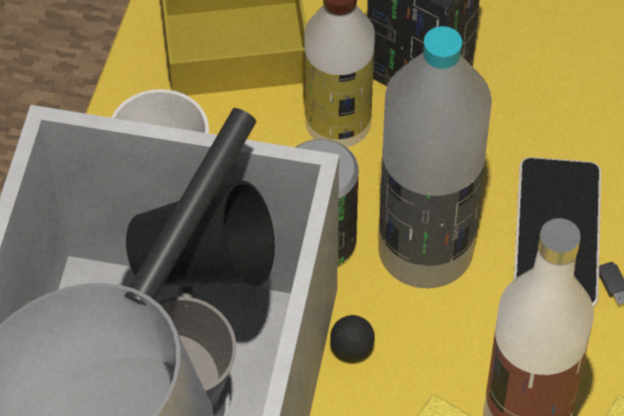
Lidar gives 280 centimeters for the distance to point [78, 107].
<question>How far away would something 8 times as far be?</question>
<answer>2240 centimeters</answer>
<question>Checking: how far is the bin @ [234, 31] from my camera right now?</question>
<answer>182 centimeters</answer>
